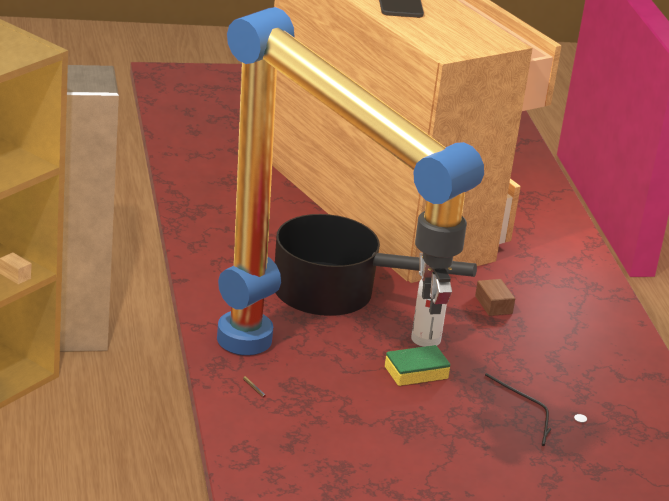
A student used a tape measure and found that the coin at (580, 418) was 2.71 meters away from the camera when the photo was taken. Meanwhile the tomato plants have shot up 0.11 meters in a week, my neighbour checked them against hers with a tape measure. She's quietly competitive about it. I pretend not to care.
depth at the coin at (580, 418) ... 2.71 meters
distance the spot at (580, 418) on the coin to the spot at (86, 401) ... 1.43 meters
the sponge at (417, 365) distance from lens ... 2.74 meters
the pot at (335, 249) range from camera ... 3.01 meters
